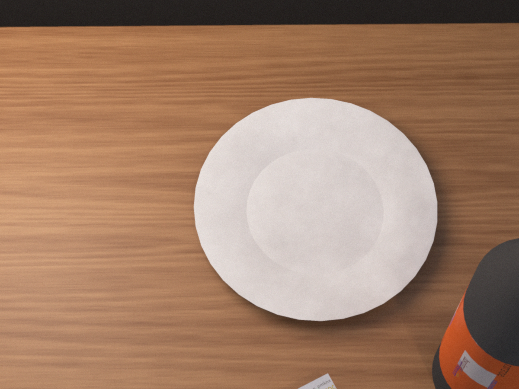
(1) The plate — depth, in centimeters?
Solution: 97.4 cm, roughly.
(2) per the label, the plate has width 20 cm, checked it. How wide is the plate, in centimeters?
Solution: No need to estimate: it's 20 cm.
